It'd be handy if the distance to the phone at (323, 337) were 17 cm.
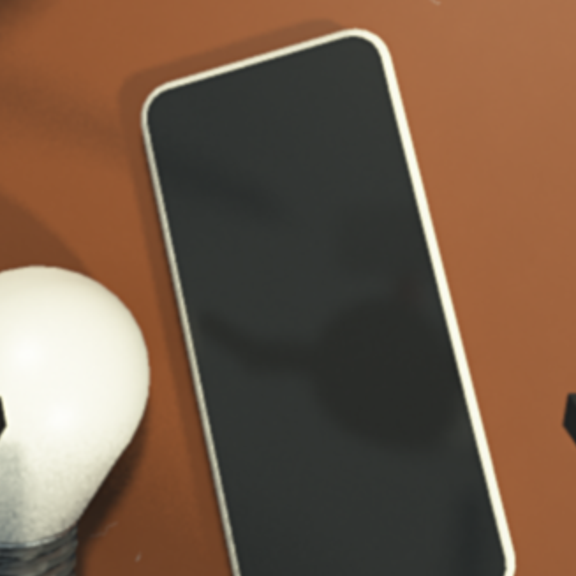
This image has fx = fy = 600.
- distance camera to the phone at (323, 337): 15.4 cm.
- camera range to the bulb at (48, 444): 12.5 cm.
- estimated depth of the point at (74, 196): 17.2 cm.
